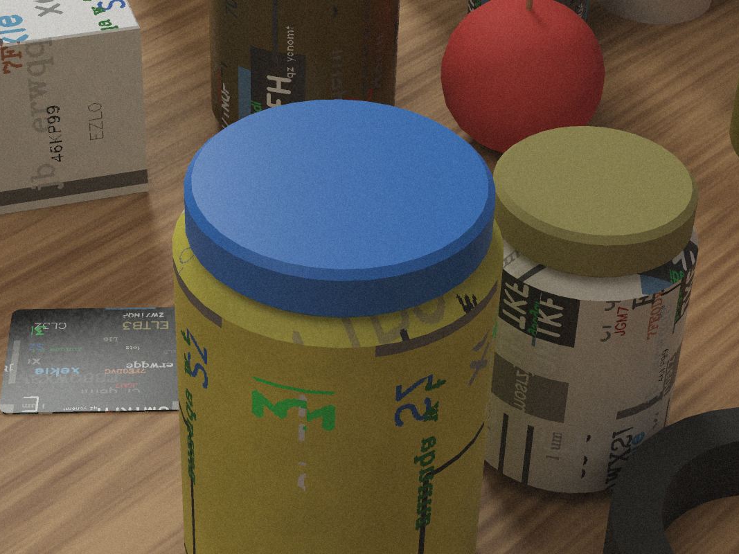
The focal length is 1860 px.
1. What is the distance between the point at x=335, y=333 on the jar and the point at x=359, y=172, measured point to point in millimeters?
It's about 48 mm.
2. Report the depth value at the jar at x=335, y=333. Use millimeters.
Looks like 454 mm.
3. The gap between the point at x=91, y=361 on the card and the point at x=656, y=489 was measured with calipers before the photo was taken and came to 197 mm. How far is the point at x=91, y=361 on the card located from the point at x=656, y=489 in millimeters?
It comes to 197 mm.
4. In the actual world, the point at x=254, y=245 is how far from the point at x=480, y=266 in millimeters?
Straight line: 61 mm.
